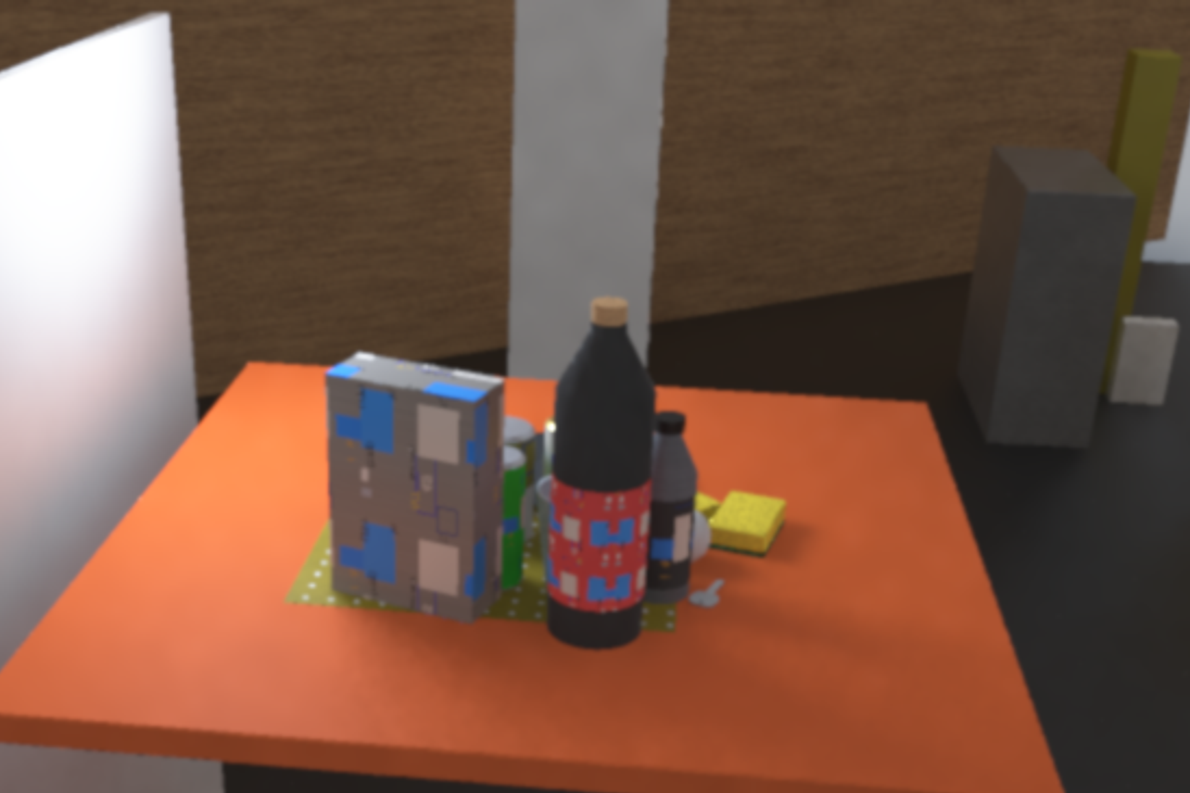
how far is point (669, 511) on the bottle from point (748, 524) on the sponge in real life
~0.17 m
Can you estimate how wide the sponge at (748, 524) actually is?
~0.07 m
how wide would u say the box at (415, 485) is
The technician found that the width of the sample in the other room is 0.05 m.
~0.16 m
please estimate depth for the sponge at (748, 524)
~1.59 m
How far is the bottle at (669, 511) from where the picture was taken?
~1.44 m
